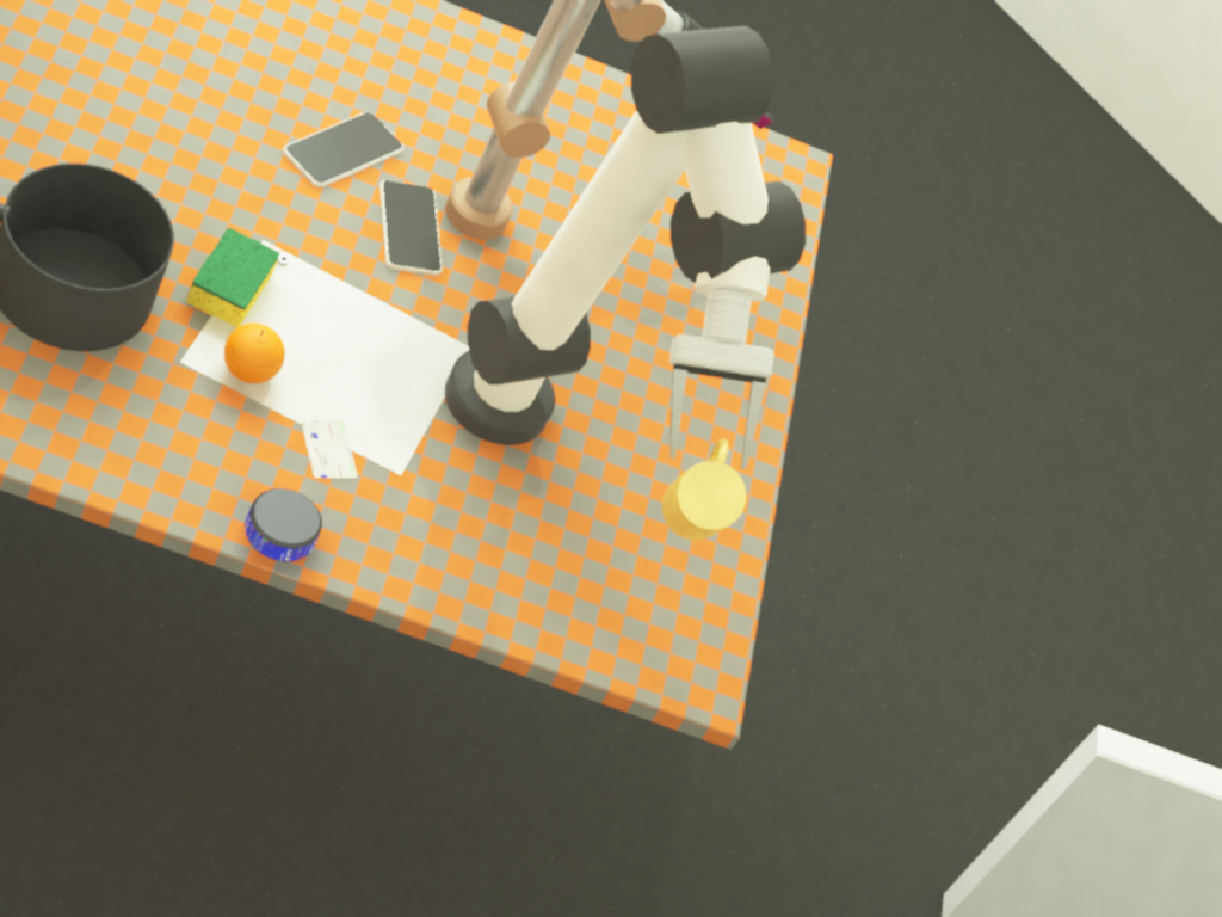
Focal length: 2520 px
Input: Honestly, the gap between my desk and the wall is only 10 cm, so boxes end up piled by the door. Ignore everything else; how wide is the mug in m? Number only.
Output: 0.07
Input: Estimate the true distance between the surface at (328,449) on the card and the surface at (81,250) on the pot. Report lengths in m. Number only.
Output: 0.4
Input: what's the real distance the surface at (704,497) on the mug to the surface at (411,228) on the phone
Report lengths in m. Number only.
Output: 0.76
